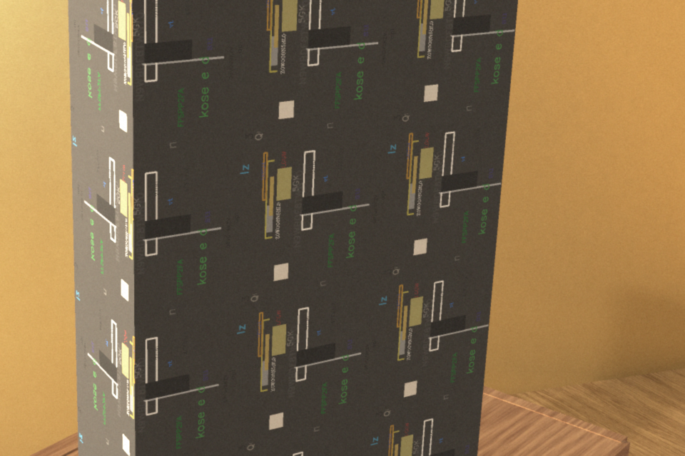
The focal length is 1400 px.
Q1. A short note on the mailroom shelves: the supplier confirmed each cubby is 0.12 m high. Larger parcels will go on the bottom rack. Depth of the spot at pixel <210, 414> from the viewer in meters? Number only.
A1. 0.561

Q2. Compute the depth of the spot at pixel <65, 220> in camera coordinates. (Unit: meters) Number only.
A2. 3.44

